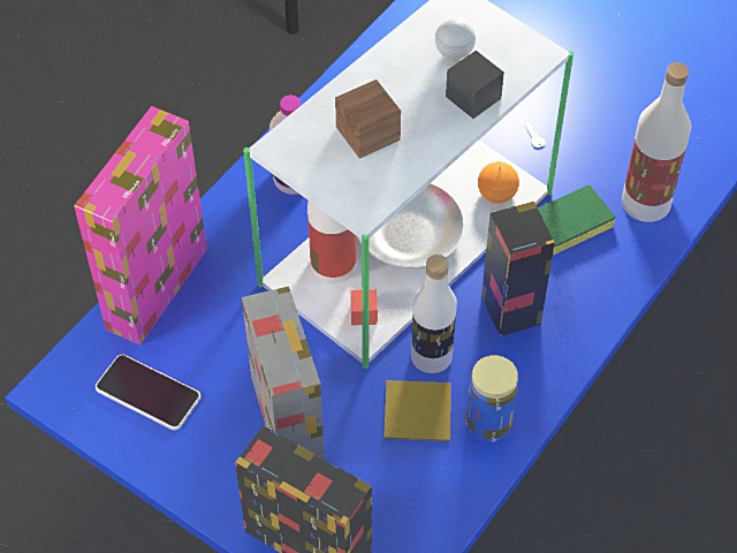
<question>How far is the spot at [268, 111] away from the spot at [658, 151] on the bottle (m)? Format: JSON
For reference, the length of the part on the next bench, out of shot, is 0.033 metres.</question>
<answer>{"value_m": 1.34}</answer>
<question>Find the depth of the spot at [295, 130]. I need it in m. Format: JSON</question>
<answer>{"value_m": 2.09}</answer>
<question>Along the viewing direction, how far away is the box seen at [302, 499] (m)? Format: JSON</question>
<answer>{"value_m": 1.91}</answer>
